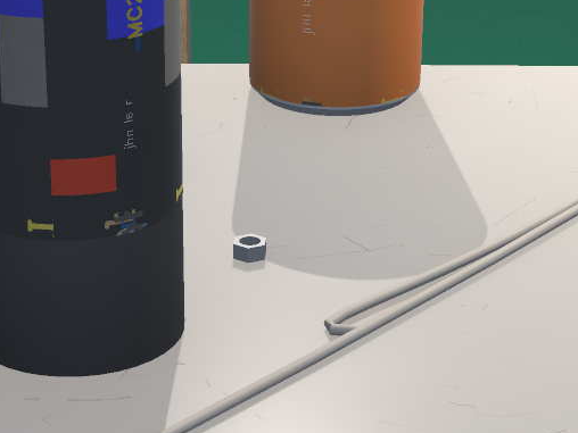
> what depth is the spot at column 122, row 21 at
0.443 meters
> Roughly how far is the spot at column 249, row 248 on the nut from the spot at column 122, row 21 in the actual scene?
0.119 meters
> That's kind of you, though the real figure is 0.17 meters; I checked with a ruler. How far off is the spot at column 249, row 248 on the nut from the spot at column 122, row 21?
0.17 meters
